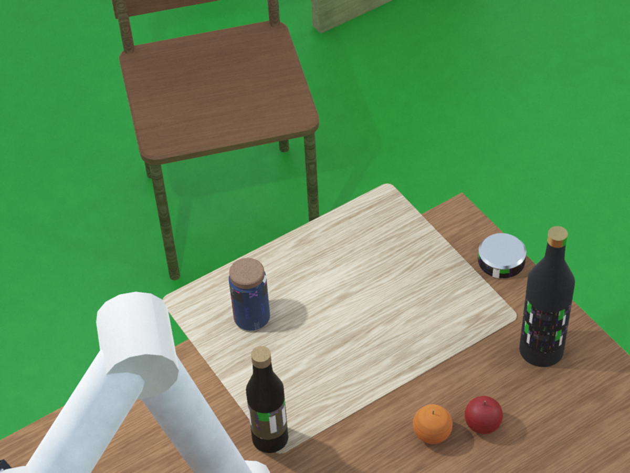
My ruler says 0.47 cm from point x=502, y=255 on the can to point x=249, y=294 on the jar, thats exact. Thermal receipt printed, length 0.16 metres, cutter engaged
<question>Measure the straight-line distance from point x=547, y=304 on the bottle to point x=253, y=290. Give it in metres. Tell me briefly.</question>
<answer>Looks like 0.49 metres.</answer>
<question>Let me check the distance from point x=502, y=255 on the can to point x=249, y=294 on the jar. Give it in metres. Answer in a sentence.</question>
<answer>It looks closer to 0.47 metres, so I'd double-check that 0.47 cm.</answer>
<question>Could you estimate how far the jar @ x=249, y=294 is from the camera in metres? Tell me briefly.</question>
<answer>2.35 metres.</answer>
